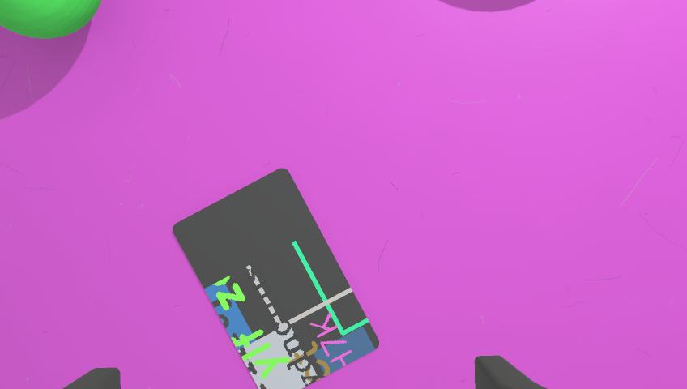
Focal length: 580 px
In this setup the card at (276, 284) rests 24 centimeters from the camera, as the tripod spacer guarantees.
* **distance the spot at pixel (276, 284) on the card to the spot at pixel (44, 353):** 10.1 centimeters
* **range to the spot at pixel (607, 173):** 24.3 centimeters
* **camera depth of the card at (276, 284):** 24 centimeters
